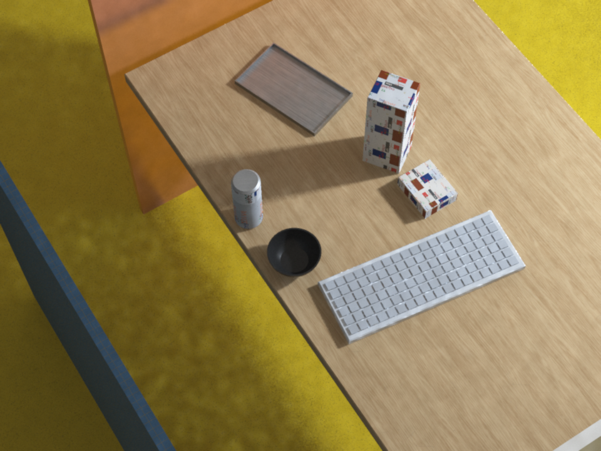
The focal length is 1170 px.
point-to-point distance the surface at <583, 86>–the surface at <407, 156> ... 1.08 m
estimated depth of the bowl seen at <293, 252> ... 2.17 m
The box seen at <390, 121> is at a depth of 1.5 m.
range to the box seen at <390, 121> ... 1.5 m
